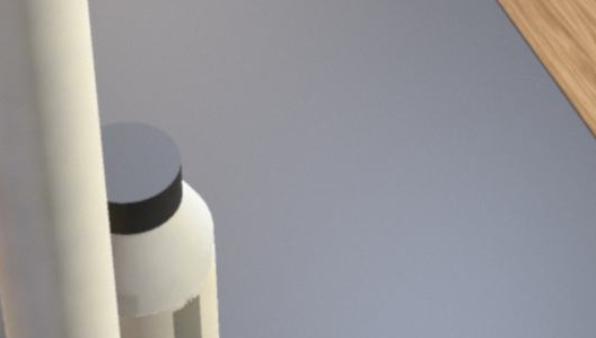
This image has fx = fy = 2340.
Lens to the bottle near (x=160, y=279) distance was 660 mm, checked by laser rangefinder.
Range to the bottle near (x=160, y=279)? 660 mm.
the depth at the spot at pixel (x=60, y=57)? ~330 mm.
